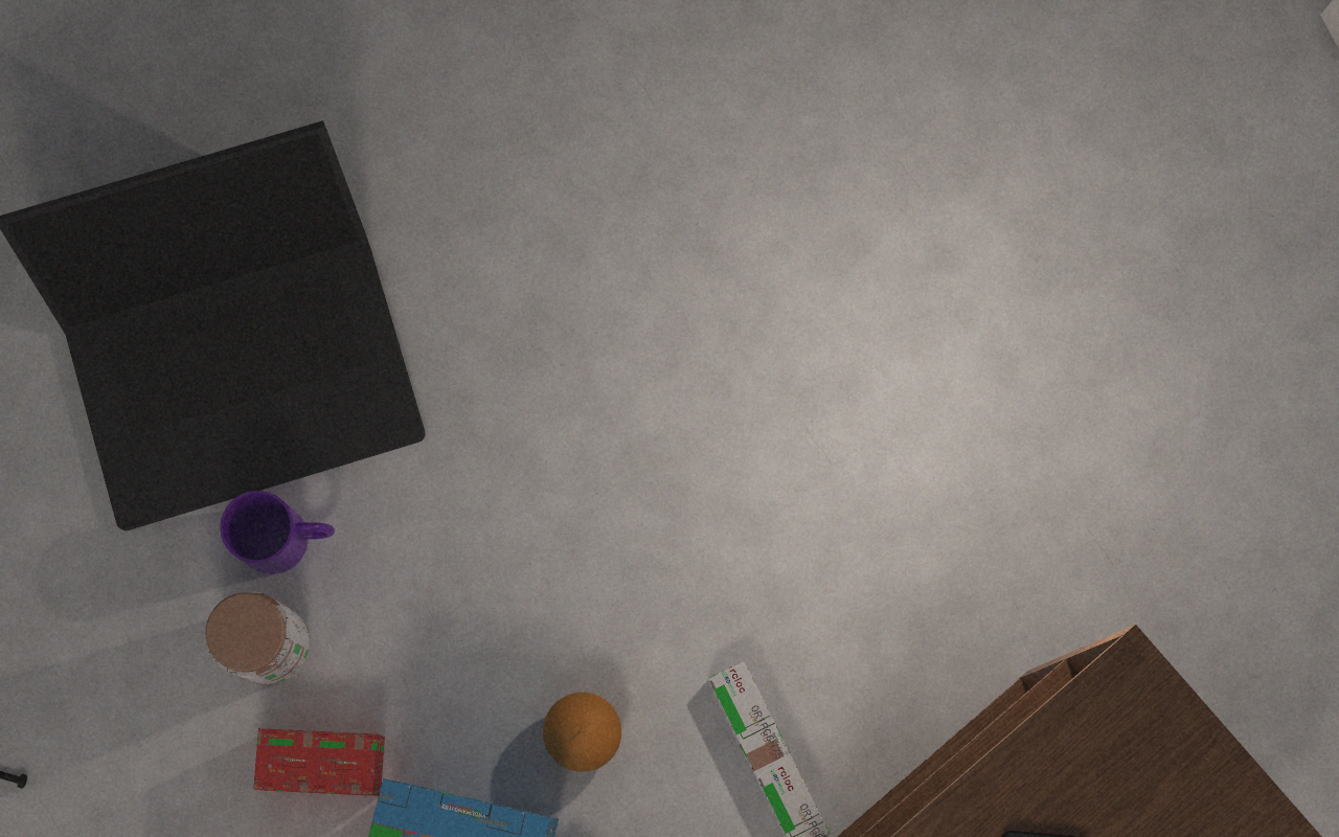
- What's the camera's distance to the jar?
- 7.6 feet
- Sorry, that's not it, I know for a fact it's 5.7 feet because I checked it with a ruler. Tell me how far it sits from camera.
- 5.7 feet
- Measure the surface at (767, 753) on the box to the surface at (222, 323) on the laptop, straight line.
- 1.9 feet
